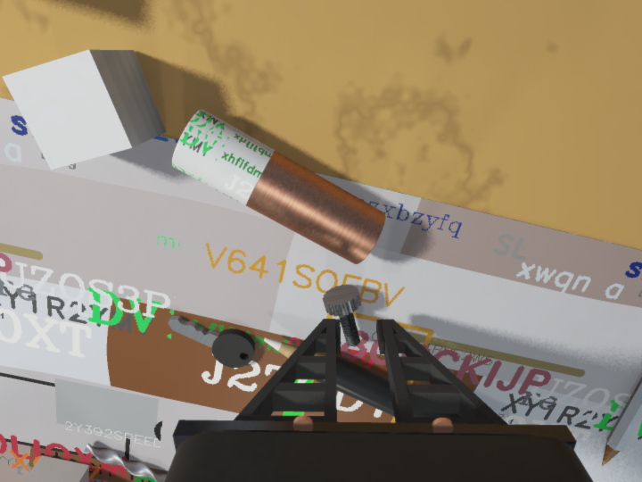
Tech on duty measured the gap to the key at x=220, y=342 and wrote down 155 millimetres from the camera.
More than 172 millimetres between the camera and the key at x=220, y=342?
No
